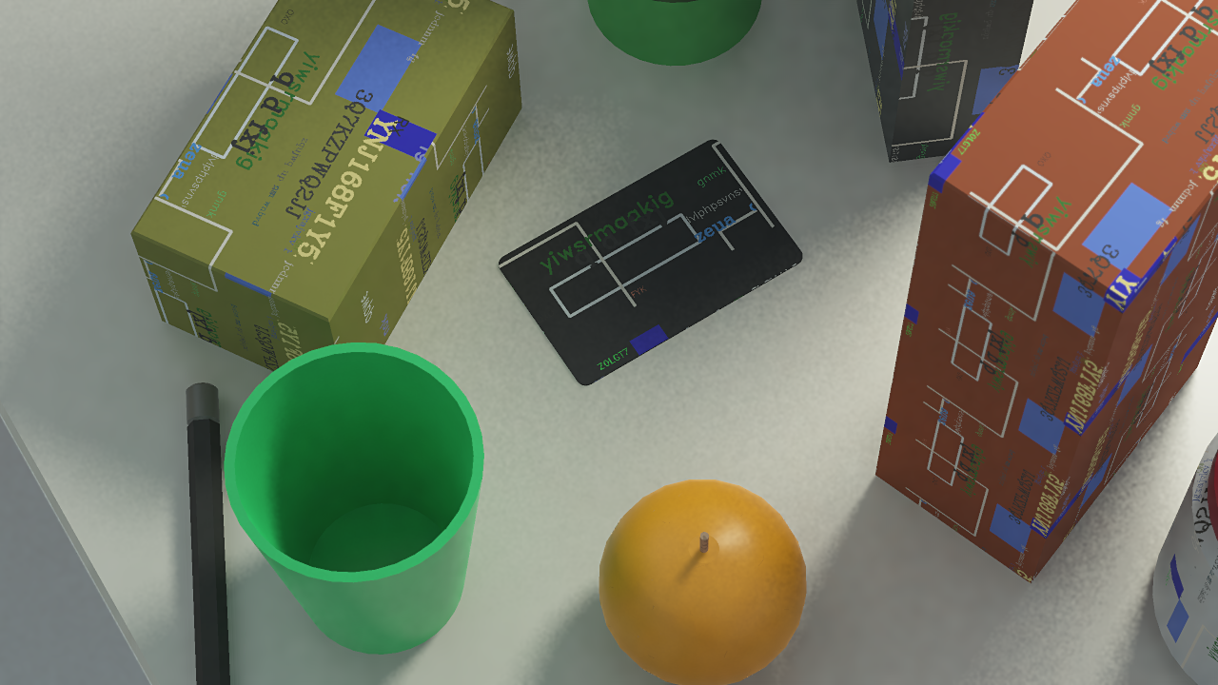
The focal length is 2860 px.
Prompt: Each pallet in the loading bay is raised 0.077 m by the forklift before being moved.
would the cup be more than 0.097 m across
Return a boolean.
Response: false

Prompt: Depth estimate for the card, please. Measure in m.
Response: 0.931 m

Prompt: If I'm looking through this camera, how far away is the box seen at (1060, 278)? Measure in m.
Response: 0.716 m

